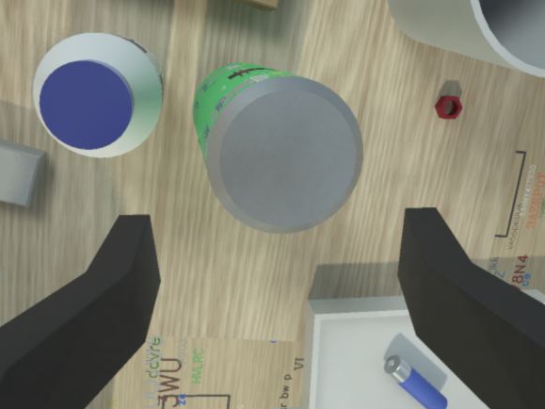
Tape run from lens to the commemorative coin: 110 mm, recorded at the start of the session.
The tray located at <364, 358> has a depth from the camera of 361 mm.
